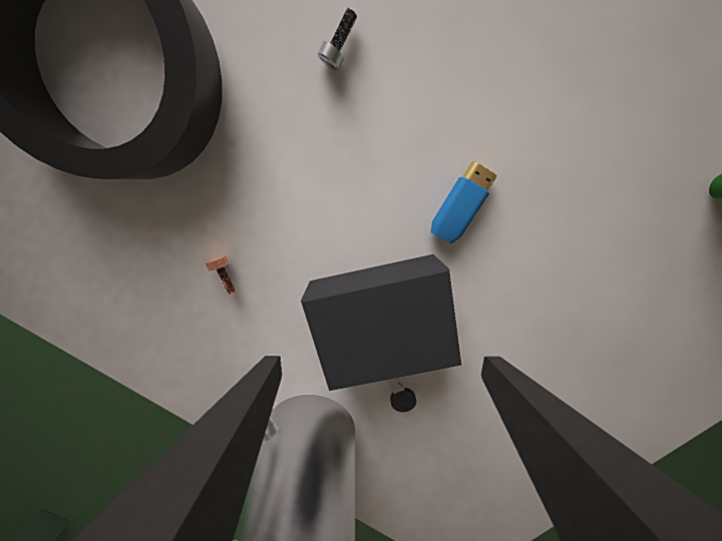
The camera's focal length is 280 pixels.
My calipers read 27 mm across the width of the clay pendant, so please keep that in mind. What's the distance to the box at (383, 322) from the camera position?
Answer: 147 mm
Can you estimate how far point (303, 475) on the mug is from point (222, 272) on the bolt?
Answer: 120 mm
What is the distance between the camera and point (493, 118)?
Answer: 147 mm
